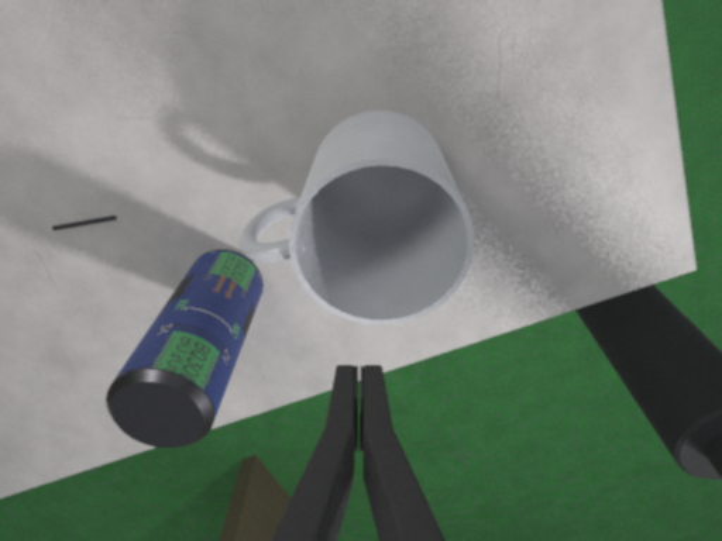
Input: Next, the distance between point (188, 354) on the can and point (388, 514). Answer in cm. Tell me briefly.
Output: Estimated: 16.1cm.
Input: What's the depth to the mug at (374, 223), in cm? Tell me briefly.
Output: The mug at (374, 223) sits about 32.4cm away.
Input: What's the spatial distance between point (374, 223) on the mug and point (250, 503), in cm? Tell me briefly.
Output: About 137.1cm apart.
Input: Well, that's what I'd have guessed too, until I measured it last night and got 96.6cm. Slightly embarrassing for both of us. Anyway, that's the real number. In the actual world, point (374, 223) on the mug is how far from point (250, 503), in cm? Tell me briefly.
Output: It comes to 96.6cm.
